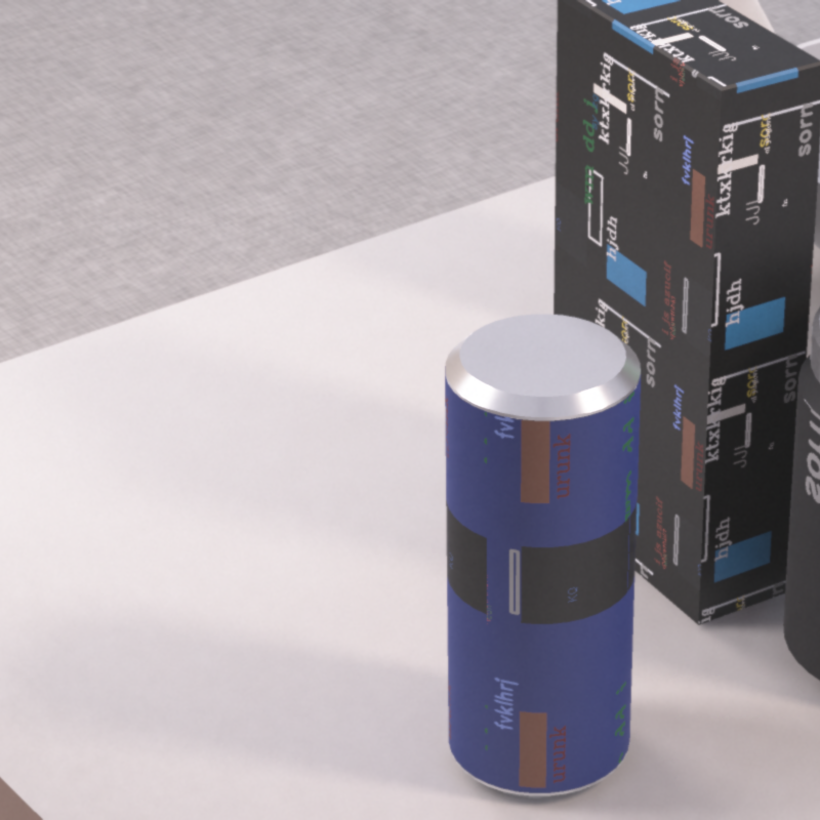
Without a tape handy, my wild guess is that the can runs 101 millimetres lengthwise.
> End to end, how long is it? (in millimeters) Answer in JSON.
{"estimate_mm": 140}
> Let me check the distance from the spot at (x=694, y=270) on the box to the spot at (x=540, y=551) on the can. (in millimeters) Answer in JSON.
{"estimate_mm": 113}
